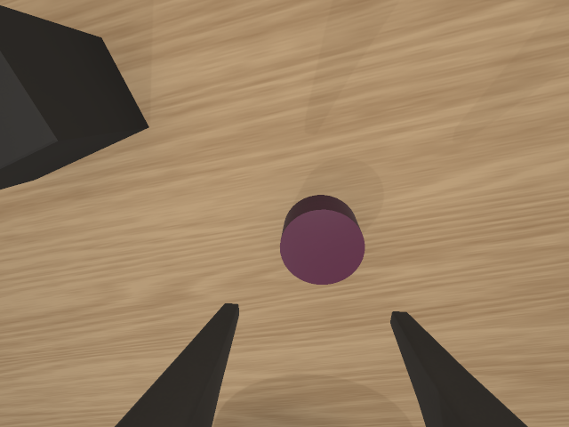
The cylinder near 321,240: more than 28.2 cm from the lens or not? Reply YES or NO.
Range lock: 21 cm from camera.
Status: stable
NO

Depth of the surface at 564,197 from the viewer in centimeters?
21.9 cm

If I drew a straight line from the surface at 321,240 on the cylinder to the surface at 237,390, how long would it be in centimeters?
23 cm

